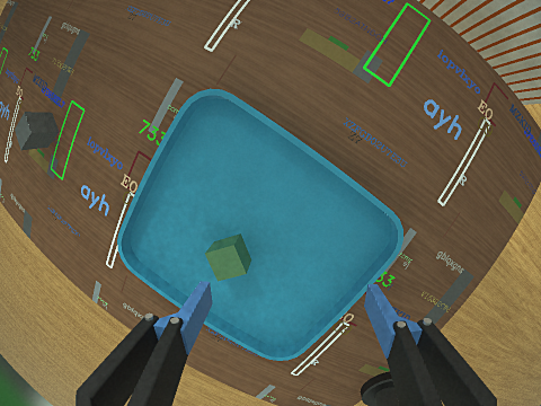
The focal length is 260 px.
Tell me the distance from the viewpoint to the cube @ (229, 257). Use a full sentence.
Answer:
The z-distance from the camera to the cube @ (229, 257) is 28.5 centimetres.
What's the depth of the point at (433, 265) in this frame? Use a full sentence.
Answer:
The camera sees the point at (433, 265) at a depth of 30.5 centimetres.
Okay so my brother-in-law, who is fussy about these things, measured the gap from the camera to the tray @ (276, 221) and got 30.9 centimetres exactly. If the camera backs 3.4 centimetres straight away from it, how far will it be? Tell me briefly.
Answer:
Going by the figure you gave, it's 34.3 centimetres.
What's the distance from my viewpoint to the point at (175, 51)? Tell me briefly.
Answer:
The depth at the point at (175, 51) is 27.6 centimetres.
